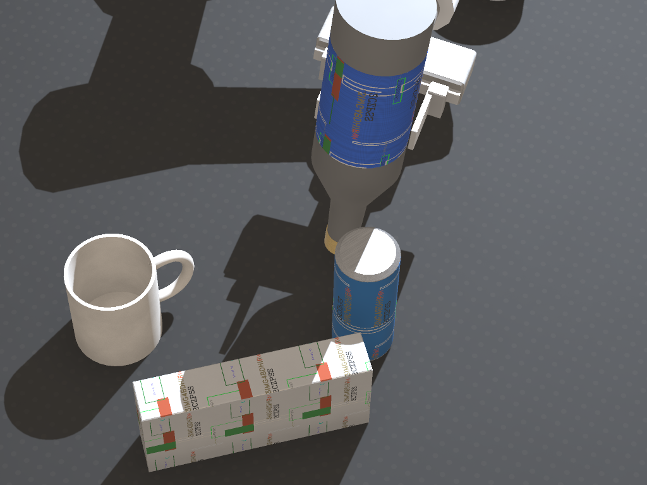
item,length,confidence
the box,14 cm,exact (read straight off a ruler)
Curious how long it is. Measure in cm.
14 cm
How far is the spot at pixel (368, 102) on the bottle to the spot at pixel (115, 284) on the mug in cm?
23 cm
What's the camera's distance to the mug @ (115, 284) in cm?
114 cm
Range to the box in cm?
104 cm
